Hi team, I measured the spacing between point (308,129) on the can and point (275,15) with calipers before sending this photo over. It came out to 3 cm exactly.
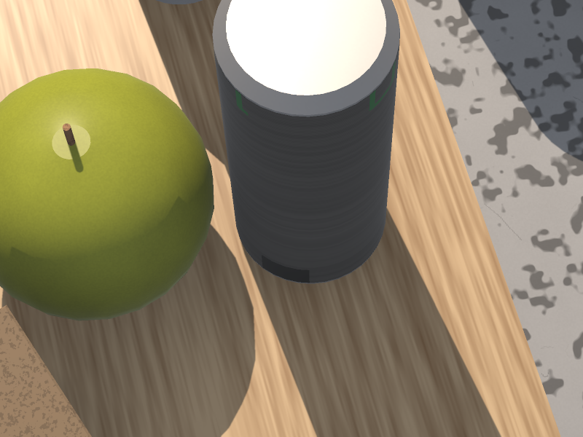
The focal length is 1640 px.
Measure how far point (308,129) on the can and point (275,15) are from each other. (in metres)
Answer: 0.03
